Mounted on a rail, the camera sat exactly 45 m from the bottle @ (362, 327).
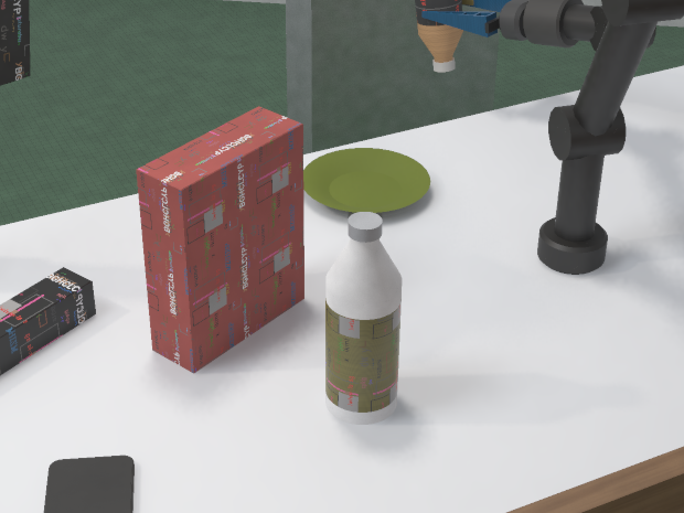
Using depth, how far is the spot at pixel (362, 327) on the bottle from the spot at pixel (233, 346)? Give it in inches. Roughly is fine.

Approx. 8 inches.

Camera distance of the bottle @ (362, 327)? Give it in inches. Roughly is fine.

I think there's been a mix-up: it looks like 45 inches, not 45 m.

